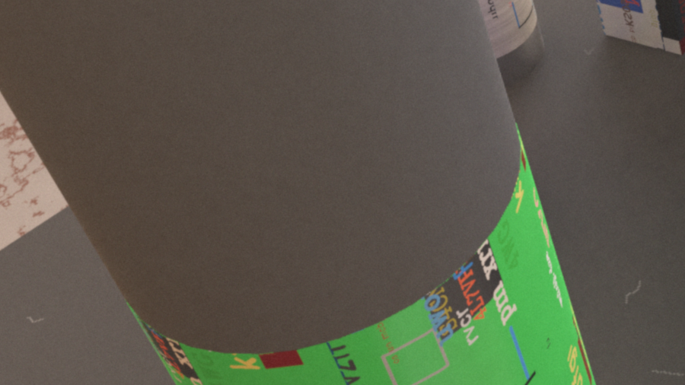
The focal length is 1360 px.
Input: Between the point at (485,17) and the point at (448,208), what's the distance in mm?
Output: about 294 mm
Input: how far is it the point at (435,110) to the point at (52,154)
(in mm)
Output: about 66 mm
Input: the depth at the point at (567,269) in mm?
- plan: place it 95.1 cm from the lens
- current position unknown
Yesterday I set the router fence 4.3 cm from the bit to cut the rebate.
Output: about 460 mm
